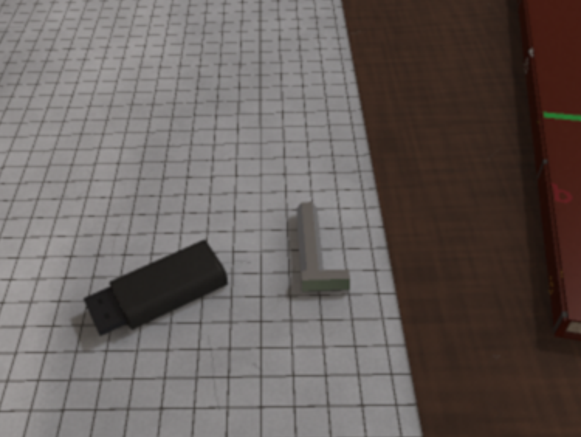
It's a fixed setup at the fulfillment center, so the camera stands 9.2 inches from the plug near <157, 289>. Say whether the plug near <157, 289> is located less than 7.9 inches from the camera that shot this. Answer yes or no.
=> no
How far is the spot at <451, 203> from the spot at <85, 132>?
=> roughly 7.3 inches
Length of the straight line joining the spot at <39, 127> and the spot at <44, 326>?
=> roughly 5 inches
